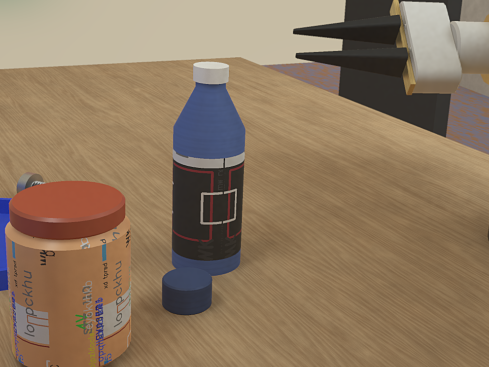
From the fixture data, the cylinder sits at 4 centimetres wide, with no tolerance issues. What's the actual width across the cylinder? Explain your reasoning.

Actual span = 4.0 cm (from the question)
So the width is 4.0 cm.
